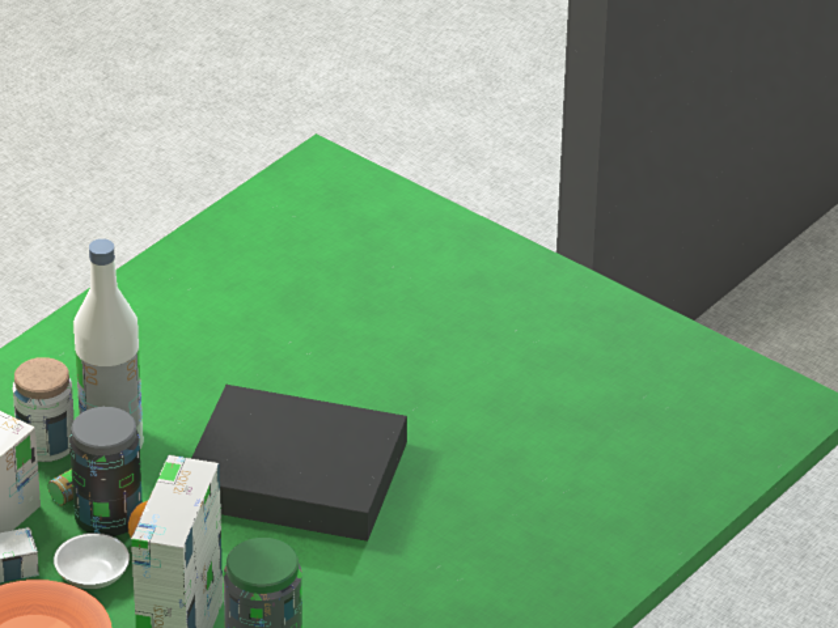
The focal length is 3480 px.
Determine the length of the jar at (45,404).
approx. 0.4 feet
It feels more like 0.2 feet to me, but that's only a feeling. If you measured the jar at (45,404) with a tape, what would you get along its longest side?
approx. 0.4 feet
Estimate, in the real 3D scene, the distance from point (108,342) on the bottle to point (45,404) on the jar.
approx. 0.4 feet
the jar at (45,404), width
approx. 0.2 feet
